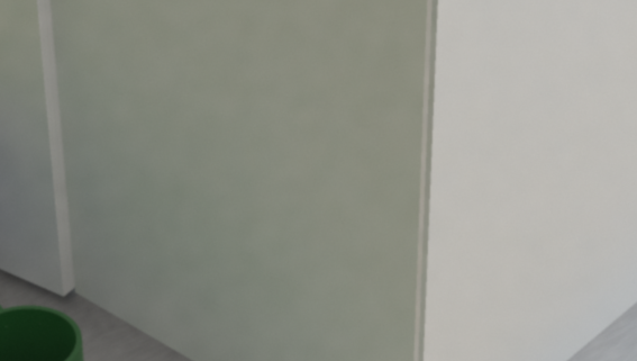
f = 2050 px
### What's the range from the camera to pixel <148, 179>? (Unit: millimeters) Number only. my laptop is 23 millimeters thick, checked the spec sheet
1180

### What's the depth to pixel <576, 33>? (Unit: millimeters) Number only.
1084

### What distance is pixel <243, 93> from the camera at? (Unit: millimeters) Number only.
1088

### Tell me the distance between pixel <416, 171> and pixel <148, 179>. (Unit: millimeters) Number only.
214

